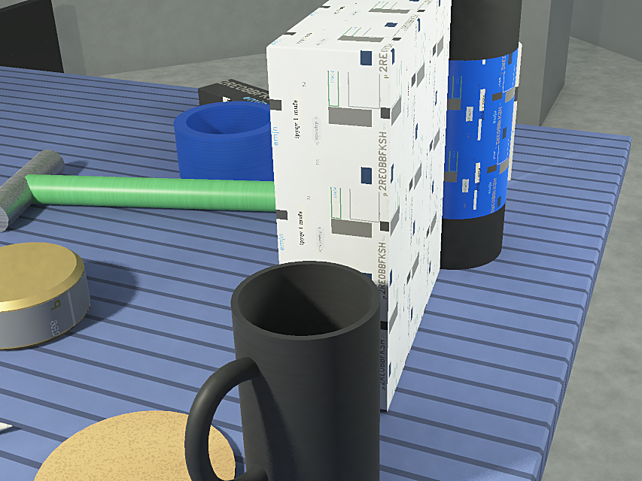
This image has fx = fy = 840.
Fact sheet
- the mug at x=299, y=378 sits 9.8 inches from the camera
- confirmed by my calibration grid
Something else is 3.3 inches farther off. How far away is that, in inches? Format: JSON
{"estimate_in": 13.1}
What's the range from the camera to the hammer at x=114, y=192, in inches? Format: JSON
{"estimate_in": 19.3}
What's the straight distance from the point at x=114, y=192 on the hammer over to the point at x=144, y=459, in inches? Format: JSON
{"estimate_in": 8.7}
